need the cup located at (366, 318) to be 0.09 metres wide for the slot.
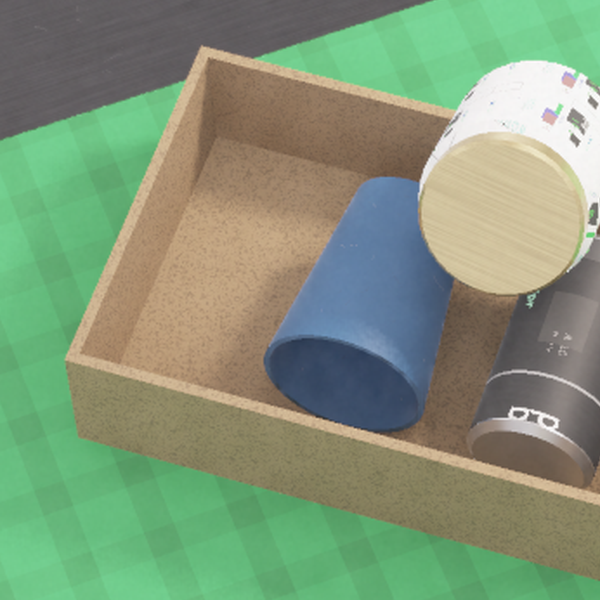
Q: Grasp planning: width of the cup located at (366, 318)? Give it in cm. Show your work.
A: Depth ~ 205.0 cm
Edges: (303, 284), (445, 319)
Size in the image = sqrt((445 - 303)**2 + (319 - 284)**2) = 146 px
Focal length ~ 4110 px
True size = depth * size in the image / focal length = 205.0 * 146 / 4110 = 7.3 cm
